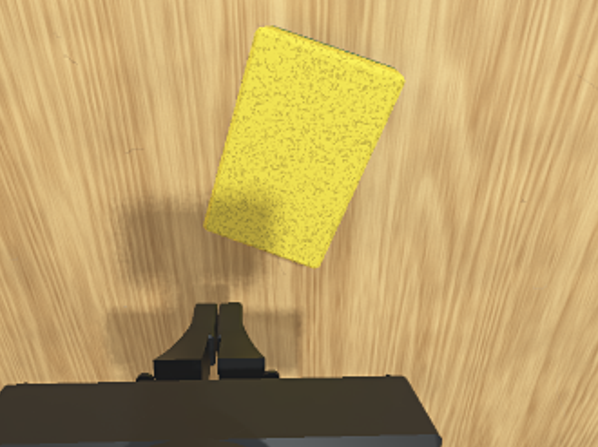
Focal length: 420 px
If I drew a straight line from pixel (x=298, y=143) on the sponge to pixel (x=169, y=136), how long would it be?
Approximately 8 cm
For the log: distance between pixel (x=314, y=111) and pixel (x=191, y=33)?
Approximately 7 cm
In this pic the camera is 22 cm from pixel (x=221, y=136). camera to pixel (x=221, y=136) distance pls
22 cm
